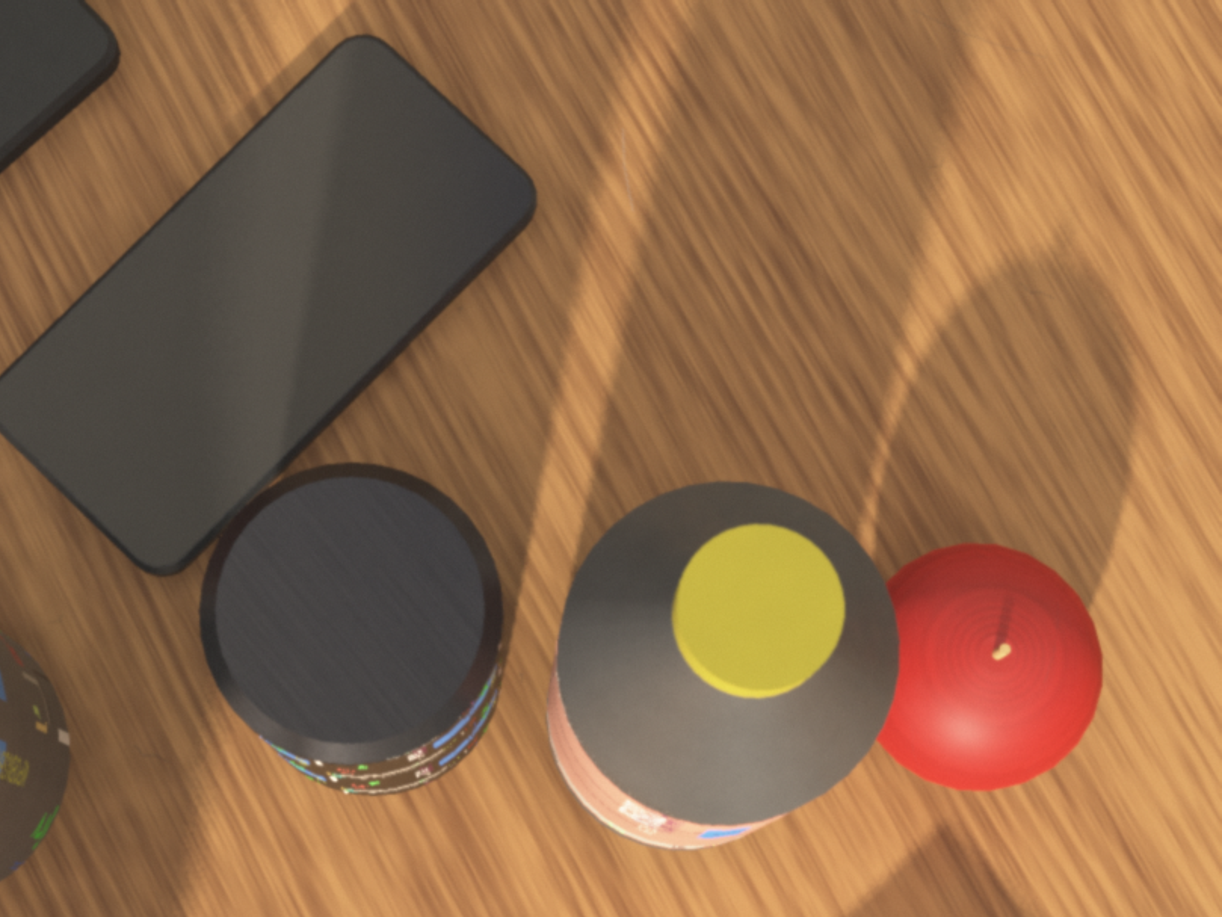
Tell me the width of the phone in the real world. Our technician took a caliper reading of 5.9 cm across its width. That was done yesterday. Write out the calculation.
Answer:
Actual size ≈ 5.9 cm (as stated)
Answer: 5.9 cm
